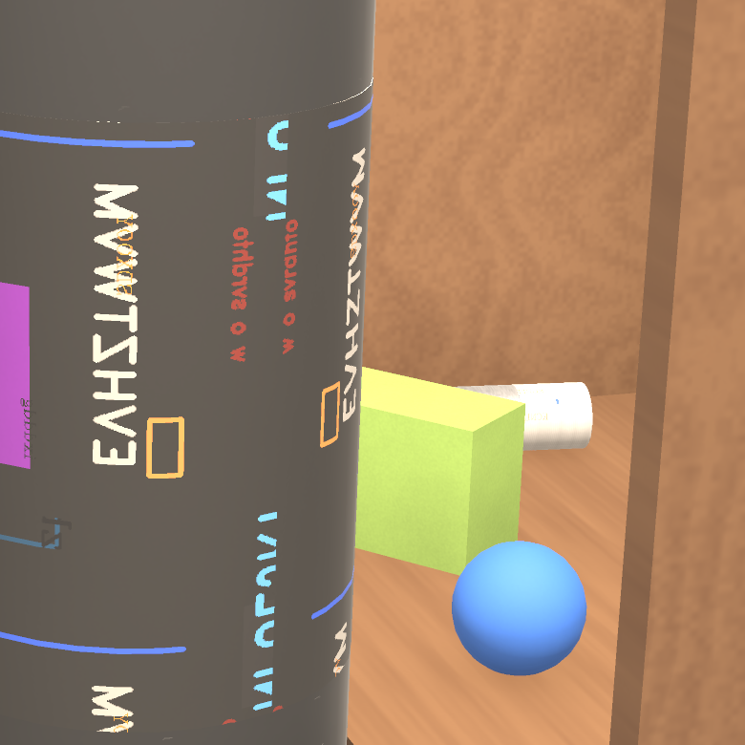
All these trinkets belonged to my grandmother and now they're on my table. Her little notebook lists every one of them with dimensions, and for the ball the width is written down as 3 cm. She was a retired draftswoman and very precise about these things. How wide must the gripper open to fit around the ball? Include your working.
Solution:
True span = 3.0 cm (from the question)
Answer: 3.0 cm
